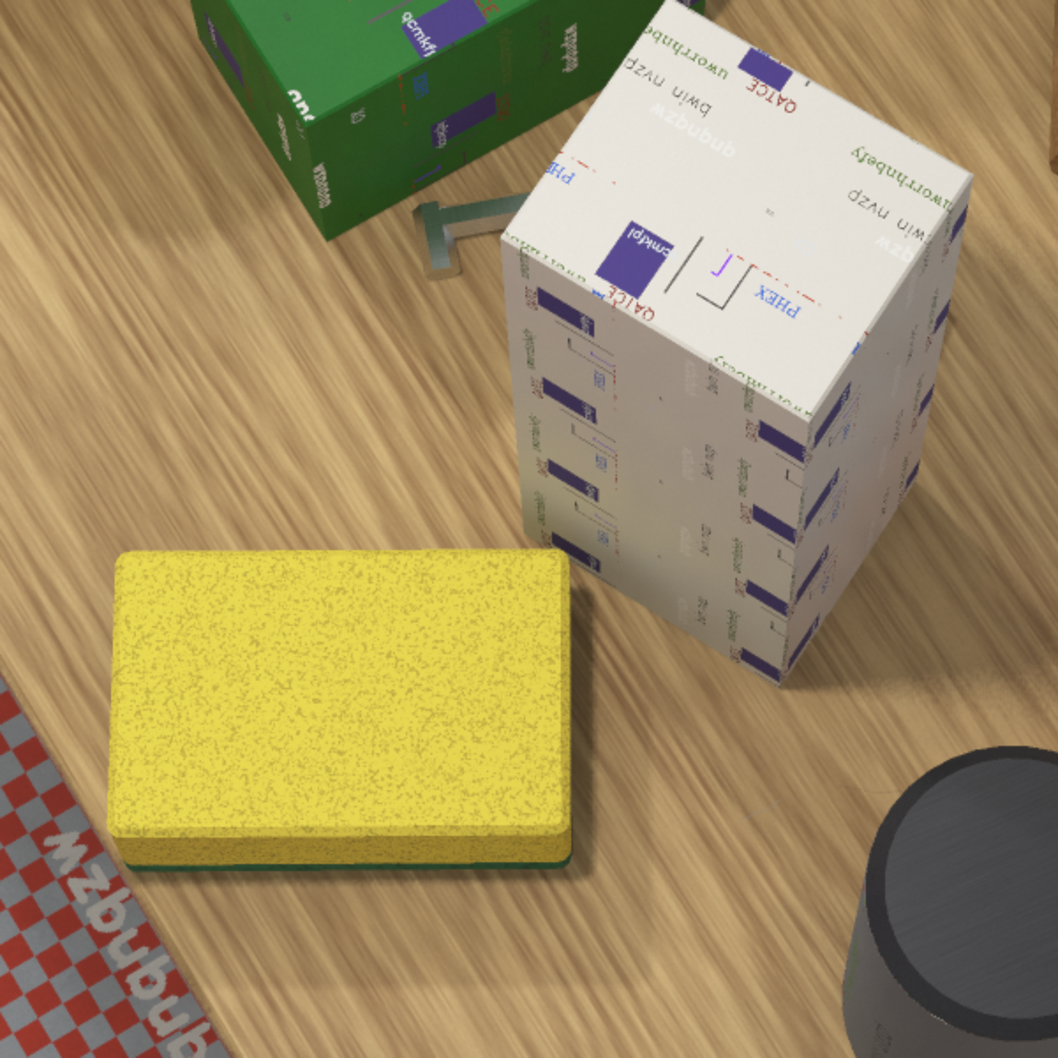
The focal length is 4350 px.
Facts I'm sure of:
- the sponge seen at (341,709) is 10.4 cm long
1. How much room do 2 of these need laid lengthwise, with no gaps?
20.8 cm
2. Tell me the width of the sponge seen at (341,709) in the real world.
7.4 cm
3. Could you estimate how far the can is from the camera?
89.4 cm
